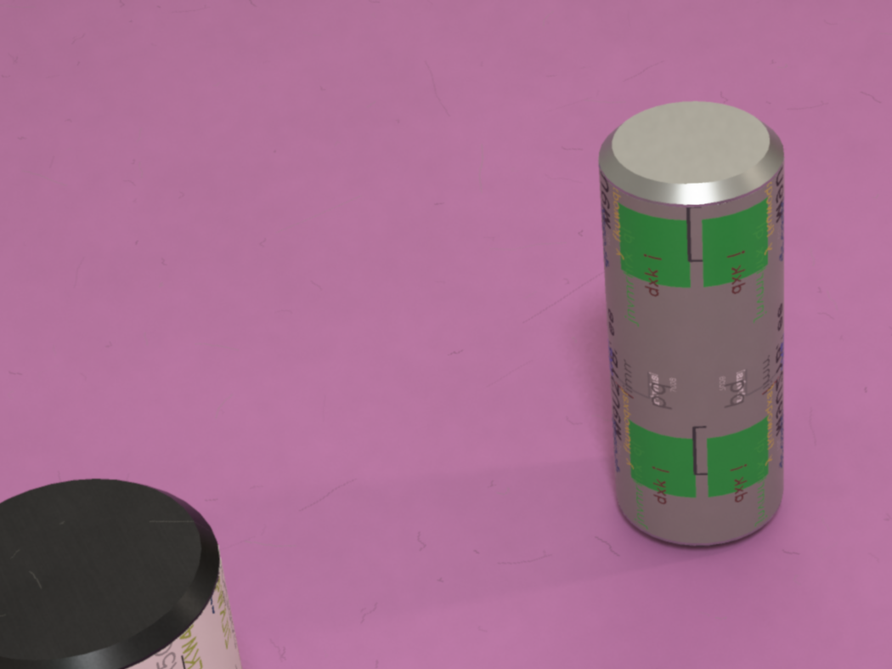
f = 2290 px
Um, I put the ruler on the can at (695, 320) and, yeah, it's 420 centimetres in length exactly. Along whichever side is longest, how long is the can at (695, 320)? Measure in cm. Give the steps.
420 centimetres can't be right, so I'll go by the picture.
Depth: about 68.9 cm
Opposite edges: (691, 101), (691, 546)
Apparent size = 546 - 101 = 445 px
True size = depth * apparent size / focal length = 68.9 * 445 / 2290 = 13.4 cm
